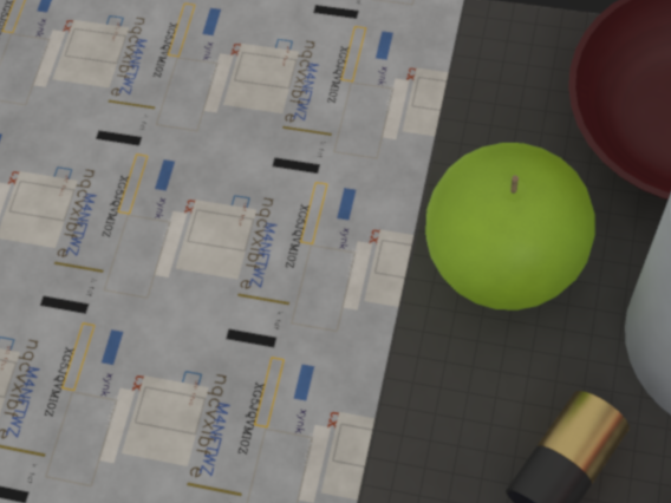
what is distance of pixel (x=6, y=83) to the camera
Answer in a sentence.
The depth at pixel (x=6, y=83) is 1712 millimetres.
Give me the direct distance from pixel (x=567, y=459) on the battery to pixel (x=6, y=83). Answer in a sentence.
The straight-line distance between pixel (x=567, y=459) on the battery and pixel (x=6, y=83) is 1404 millimetres.
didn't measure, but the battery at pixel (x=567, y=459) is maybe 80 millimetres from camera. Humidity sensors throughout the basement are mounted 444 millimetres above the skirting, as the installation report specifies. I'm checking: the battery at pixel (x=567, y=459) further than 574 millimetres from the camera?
No.
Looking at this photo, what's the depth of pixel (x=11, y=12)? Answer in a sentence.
The depth at pixel (x=11, y=12) is 1763 millimetres.
